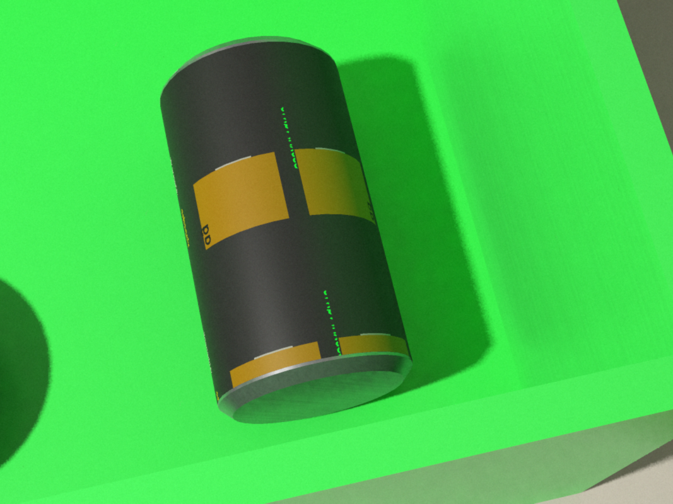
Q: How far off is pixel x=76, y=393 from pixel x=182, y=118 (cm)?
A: 10.8 cm
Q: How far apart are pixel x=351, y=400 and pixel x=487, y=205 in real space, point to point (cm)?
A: 8.4 cm
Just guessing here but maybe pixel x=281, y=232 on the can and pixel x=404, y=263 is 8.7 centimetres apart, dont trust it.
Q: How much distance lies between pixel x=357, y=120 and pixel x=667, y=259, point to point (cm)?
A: 21.3 cm
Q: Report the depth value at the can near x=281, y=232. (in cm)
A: 34.1 cm
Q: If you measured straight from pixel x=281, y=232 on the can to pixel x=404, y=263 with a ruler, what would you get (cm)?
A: 8 cm
